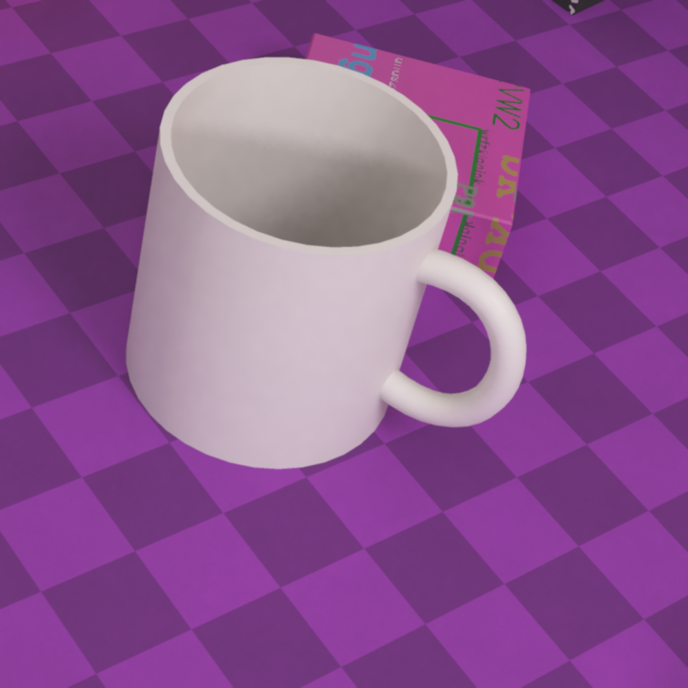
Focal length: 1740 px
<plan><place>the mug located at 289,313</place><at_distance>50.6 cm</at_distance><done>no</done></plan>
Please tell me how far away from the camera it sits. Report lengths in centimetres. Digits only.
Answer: 46.9
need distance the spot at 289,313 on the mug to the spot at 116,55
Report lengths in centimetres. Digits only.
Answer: 20.7
